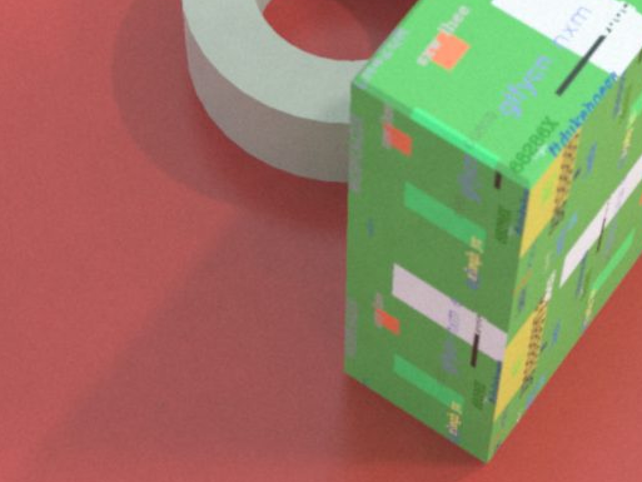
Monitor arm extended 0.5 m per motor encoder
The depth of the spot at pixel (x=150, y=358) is 0.376 m.
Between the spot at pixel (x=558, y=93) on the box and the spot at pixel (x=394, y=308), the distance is 0.058 m.
